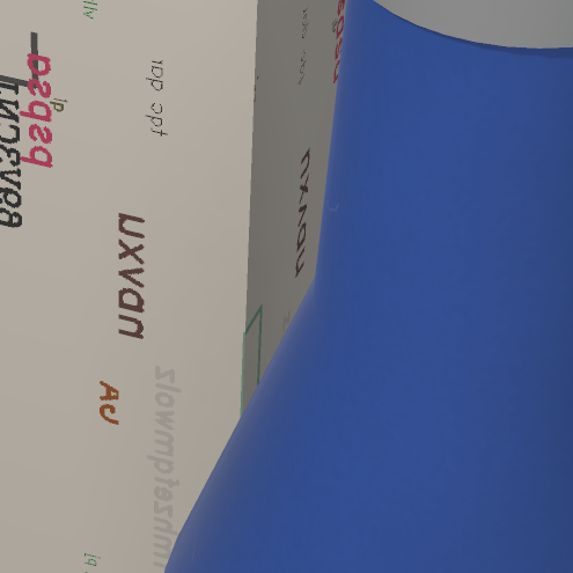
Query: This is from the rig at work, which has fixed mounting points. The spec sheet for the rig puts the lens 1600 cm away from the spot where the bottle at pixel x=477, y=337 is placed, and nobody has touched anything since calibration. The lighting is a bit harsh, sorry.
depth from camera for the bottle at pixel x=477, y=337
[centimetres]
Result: I think there's been a mix-up: it looks like 22.3 cm, not 1600 cm.
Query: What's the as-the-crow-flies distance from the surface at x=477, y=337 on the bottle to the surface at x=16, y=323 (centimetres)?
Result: around 10.4 cm
